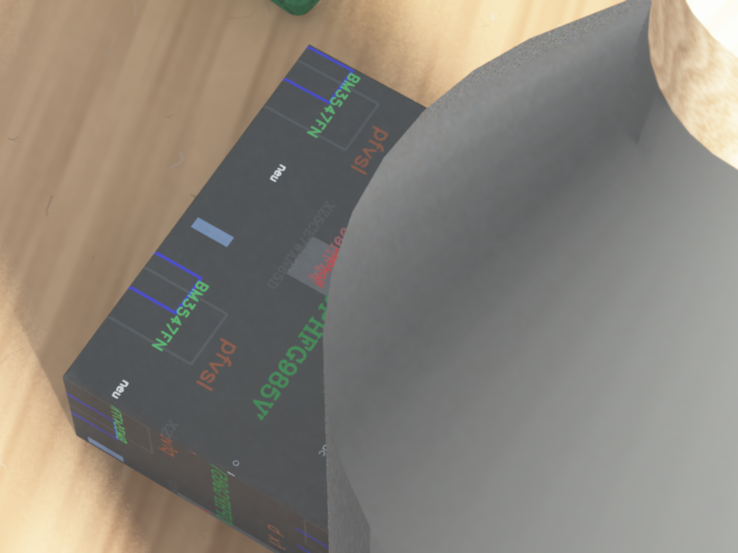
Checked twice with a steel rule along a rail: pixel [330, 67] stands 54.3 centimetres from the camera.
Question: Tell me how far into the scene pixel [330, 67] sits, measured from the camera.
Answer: 54.3 centimetres.

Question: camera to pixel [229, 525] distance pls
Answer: Approx. 52.9 centimetres.

